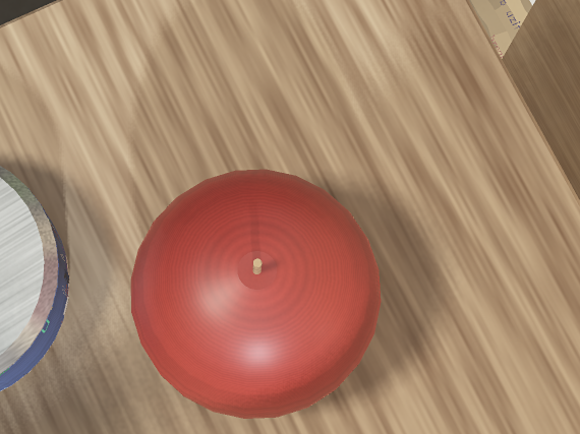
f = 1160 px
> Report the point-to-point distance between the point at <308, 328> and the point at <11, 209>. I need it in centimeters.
Between the point at <308, 328> and the point at <11, 209>, the distance is 11.2 cm.
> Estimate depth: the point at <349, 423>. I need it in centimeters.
The point at <349, 423> is at a depth of 40.6 cm.
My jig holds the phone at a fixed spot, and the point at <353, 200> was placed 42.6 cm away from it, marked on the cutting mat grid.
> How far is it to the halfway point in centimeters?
Going by the figure you gave, it's 21.3 cm.
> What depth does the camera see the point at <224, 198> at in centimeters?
The camera is separated from the point at <224, 198> by 35.4 cm.
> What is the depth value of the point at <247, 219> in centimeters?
The point at <247, 219> sits 34.8 cm from the camera.
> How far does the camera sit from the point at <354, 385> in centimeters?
The distance from the camera to the point at <354, 385> is 40.9 cm.
